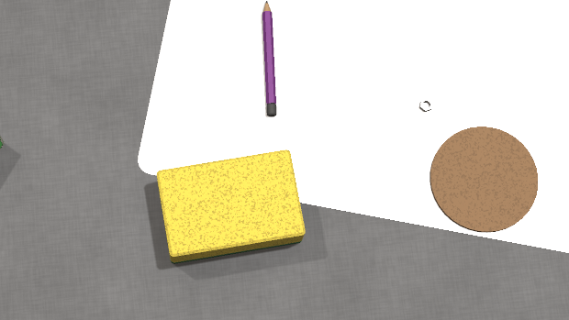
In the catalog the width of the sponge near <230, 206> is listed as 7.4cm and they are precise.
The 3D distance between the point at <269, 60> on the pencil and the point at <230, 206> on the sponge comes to 13.6cm.
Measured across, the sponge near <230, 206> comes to 7.4cm.
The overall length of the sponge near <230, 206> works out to 10.6cm.
